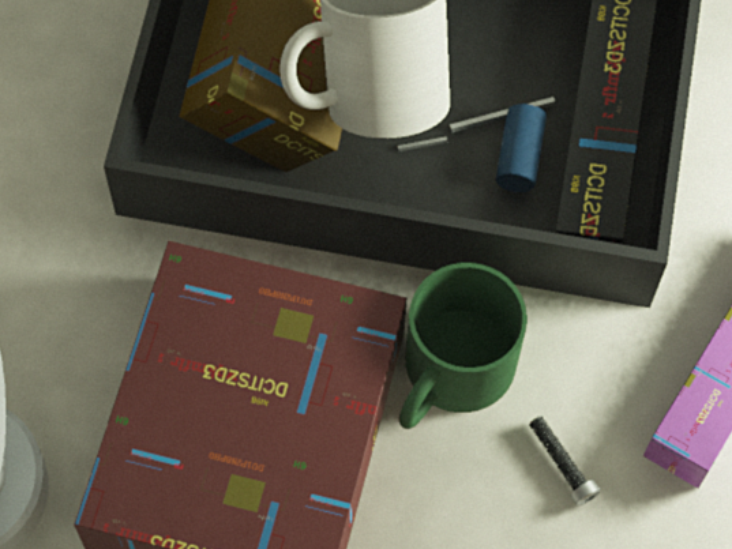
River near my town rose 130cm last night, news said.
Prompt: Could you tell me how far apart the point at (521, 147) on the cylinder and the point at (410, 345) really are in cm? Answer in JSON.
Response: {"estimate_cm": 18}

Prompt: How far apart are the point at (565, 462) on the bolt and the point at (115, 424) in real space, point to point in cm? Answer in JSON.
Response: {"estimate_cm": 29.6}

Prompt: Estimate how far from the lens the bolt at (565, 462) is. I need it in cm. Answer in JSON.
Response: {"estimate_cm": 121.2}

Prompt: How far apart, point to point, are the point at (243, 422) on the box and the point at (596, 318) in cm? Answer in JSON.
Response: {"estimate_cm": 26.6}

